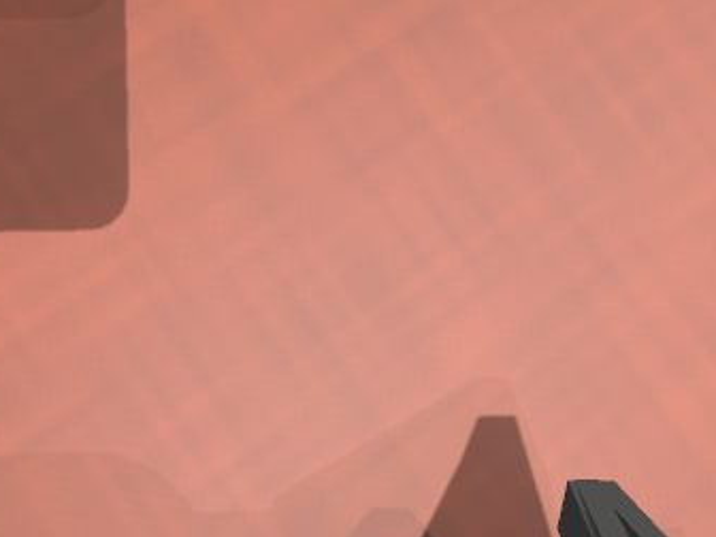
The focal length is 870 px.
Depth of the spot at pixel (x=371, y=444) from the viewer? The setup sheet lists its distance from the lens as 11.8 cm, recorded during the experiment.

11.8 cm

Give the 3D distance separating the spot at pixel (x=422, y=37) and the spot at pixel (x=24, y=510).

8.1 cm

